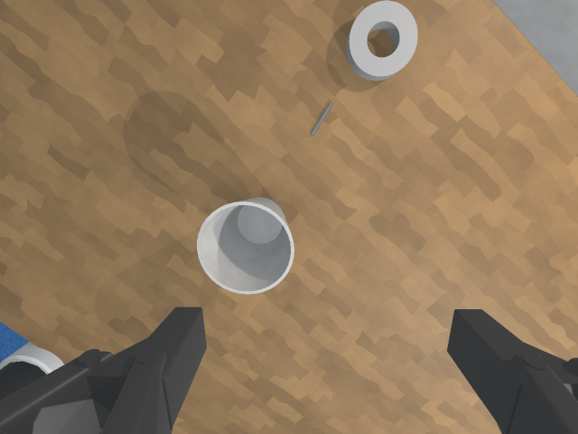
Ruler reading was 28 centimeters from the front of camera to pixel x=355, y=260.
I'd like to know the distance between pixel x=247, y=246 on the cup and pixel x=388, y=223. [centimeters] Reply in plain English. I get 13.7 centimeters.
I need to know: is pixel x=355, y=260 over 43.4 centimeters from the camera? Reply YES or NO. NO
